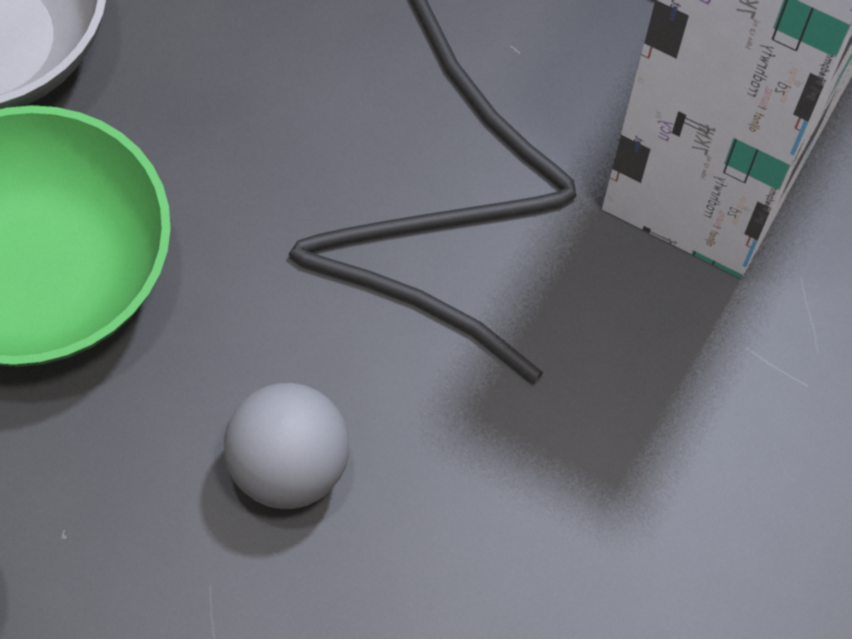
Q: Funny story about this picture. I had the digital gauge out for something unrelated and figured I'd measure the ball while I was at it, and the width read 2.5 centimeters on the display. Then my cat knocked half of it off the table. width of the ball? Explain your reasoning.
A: True size: about 2.5 cm (as stated)
There's nothing to calculate: the width is 2.5 cm.
